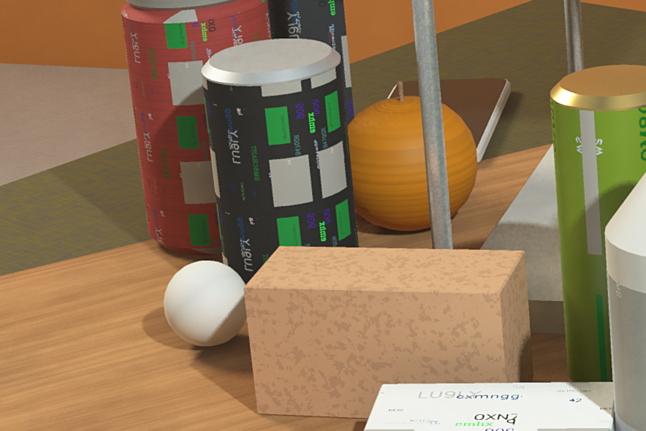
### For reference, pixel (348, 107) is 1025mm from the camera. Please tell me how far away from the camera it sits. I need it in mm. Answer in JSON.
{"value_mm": 1025}

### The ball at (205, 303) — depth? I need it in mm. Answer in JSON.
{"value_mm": 872}

